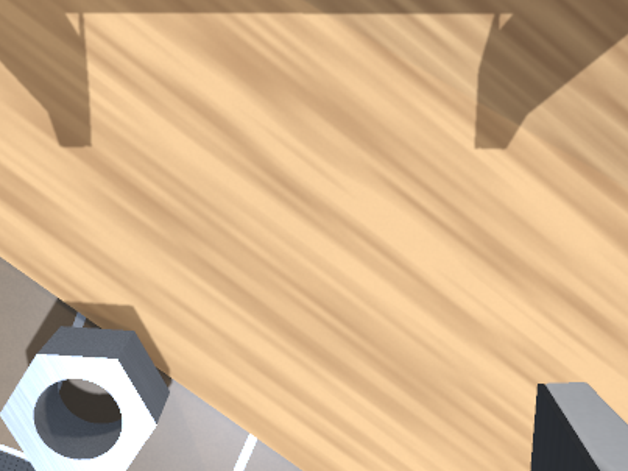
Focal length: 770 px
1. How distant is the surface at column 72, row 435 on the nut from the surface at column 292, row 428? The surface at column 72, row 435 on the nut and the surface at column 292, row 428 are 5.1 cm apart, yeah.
5.1 cm
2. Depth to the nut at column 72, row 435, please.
Approx. 17.7 cm
